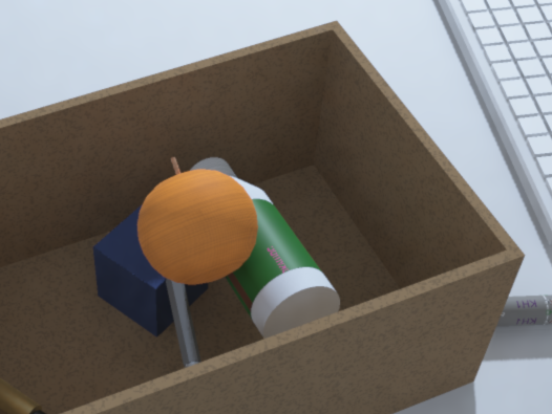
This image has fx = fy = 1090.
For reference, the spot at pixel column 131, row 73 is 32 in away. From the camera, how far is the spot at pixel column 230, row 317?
26.3 in
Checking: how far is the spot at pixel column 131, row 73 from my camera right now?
32 in
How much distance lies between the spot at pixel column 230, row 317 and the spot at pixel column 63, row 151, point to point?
5.6 in
